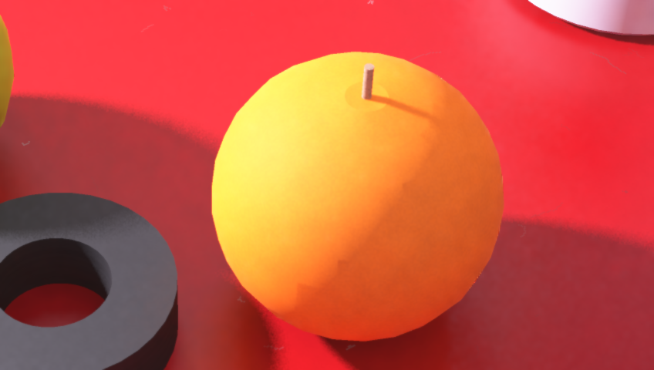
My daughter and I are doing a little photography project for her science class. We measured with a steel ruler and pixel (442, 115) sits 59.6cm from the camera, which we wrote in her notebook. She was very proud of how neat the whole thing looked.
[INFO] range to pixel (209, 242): 67.7cm
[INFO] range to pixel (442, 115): 59.6cm
